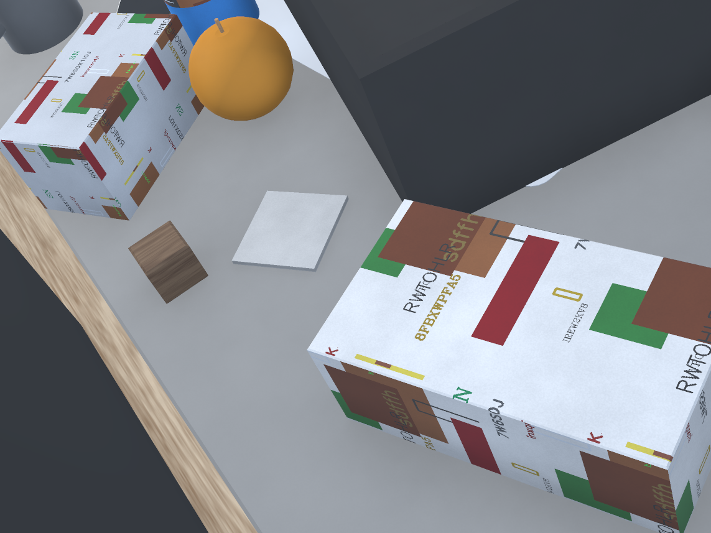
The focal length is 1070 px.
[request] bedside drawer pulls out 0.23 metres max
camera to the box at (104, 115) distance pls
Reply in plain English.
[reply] Roughly 0.66 metres.
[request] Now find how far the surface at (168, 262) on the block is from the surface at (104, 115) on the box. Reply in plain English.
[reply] My estimate is 0.11 metres.
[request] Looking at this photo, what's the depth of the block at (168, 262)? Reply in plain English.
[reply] Depth: 0.62 metres.
